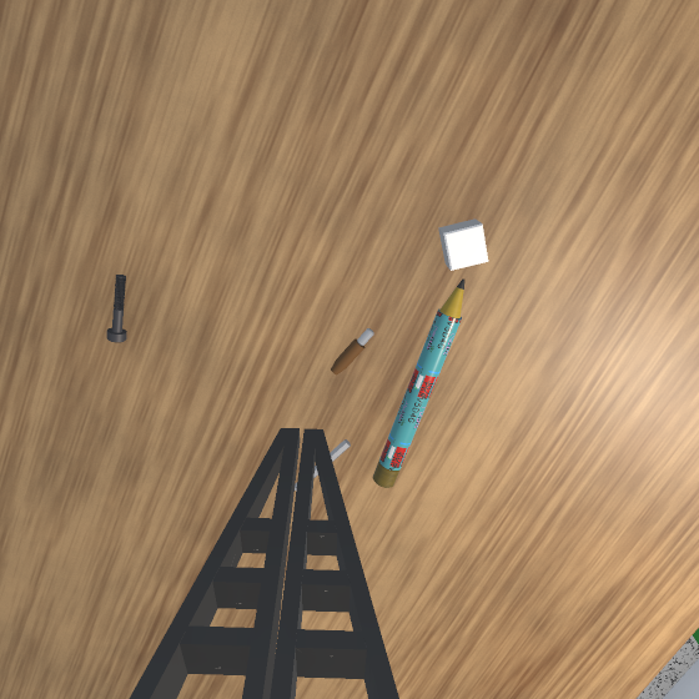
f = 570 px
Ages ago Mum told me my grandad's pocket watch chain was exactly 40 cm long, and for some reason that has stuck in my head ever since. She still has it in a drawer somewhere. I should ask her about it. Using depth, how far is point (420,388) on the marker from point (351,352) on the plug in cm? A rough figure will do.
5 cm
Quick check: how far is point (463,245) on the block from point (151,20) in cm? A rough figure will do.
20 cm
